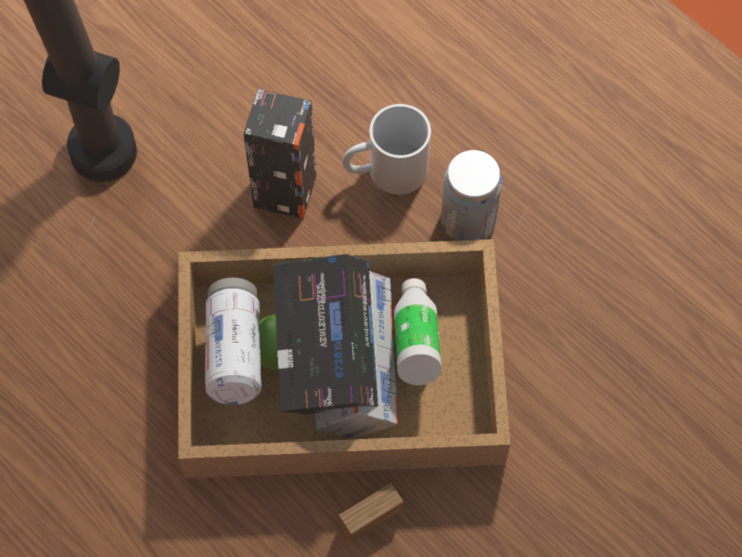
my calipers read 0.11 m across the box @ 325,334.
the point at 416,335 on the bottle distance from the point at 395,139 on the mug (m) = 0.32
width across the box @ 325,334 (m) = 0.11
